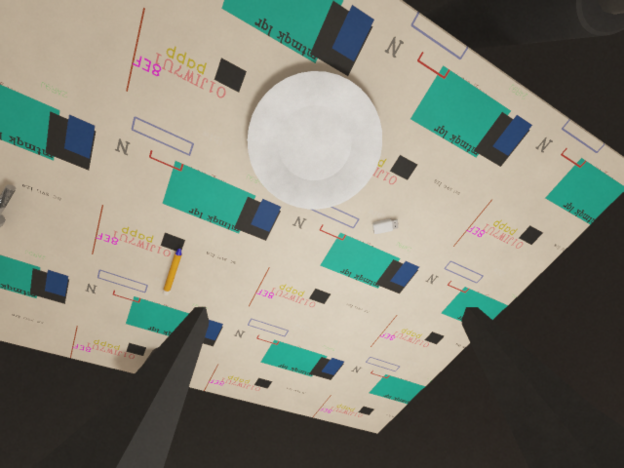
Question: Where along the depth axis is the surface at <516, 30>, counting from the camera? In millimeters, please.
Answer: roughly 414 mm

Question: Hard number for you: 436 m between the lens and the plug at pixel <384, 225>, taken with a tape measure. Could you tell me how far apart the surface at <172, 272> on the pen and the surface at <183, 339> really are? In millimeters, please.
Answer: roughly 392 mm

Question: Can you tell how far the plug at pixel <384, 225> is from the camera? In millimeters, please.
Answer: About 436 mm, going by the photo. Is 436 m a typo?

